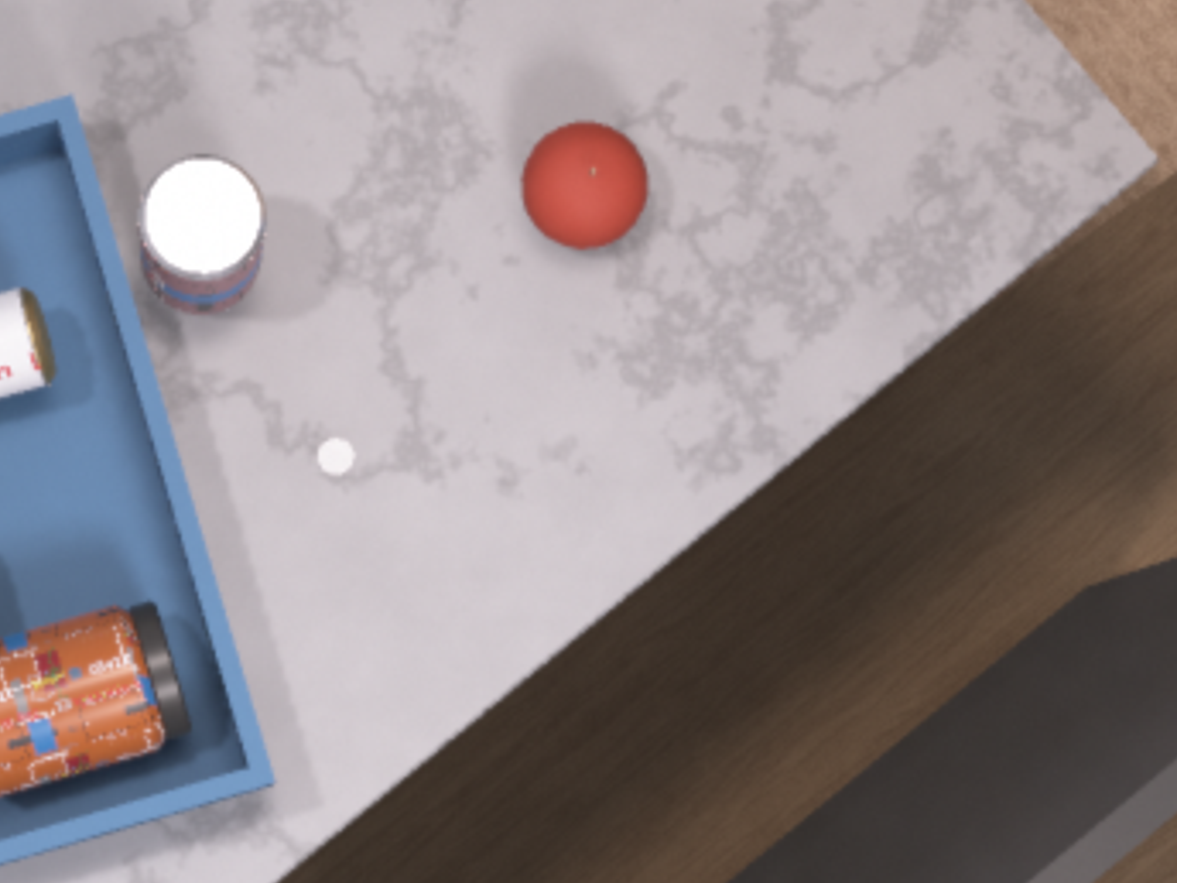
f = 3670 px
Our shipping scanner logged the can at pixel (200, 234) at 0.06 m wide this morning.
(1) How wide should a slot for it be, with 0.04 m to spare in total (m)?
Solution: 0.1
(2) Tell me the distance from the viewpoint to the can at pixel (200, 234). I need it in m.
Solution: 1.84
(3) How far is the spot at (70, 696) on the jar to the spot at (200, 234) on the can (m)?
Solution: 0.24
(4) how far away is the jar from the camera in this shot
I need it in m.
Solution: 1.86
